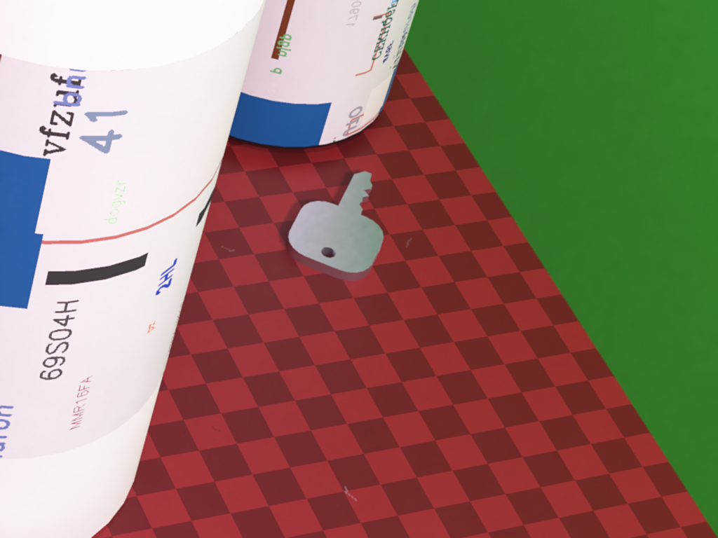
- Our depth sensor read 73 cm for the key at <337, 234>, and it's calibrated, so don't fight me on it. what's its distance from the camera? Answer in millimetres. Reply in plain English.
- 730 millimetres.
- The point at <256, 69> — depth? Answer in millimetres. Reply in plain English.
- Depth: 729 millimetres.
